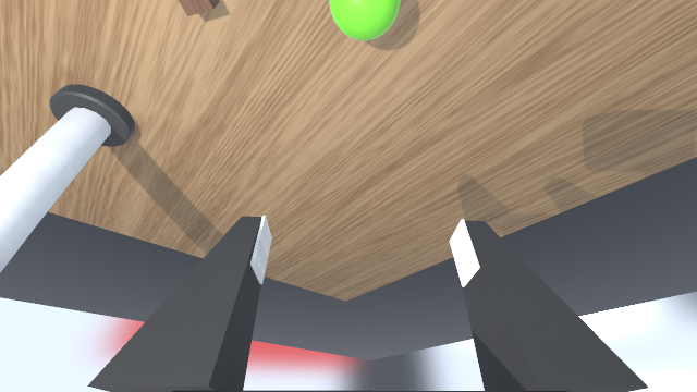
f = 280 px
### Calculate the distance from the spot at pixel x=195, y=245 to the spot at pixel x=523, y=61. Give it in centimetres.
About 73.2 centimetres

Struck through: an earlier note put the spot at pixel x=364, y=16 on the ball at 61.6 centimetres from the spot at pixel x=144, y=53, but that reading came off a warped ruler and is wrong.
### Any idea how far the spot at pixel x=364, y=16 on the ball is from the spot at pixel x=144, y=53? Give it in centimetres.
About 27.2 centimetres

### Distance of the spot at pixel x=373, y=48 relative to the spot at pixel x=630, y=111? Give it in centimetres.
About 38.1 centimetres

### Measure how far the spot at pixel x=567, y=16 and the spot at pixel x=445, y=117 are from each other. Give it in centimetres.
About 16.2 centimetres

